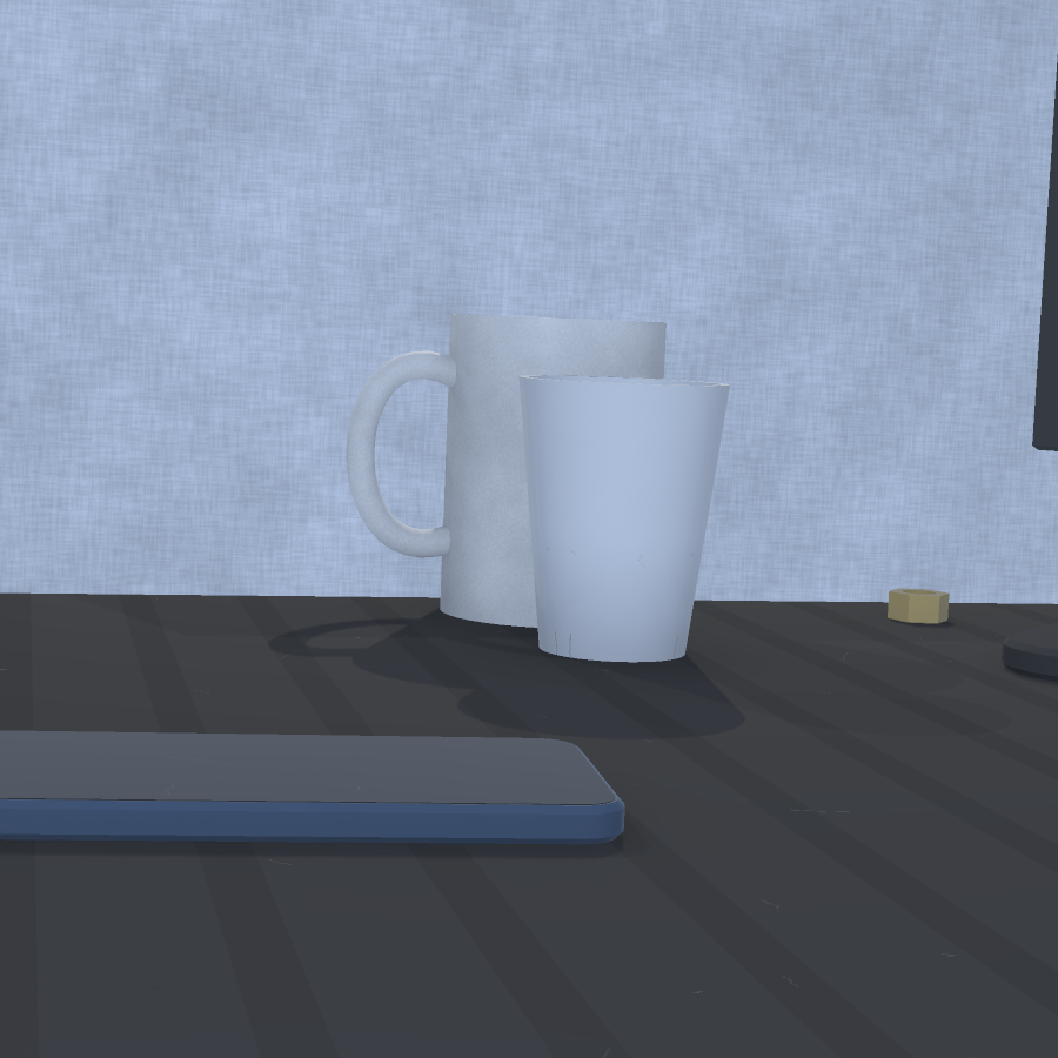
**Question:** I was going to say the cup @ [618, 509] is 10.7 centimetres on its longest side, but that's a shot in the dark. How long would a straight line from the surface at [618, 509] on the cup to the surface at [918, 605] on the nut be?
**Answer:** ~17.3 centimetres

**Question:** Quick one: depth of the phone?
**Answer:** ~43.5 centimetres

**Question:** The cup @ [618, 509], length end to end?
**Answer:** ~8.9 centimetres

